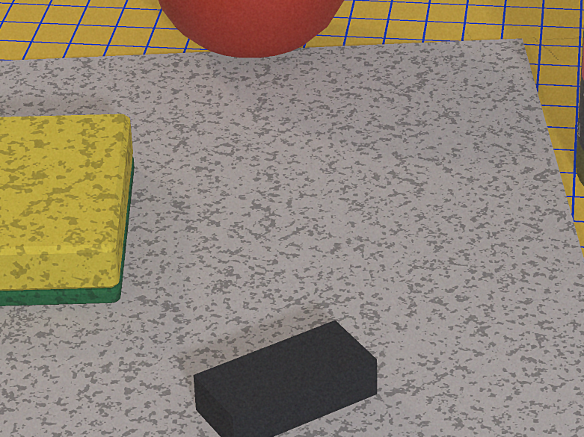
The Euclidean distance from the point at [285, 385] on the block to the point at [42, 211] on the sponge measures 0.124 m.
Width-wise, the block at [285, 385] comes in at 0.029 m.
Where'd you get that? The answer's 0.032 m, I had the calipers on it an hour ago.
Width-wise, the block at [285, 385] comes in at 0.032 m.
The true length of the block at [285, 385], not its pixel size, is 0.063 m.
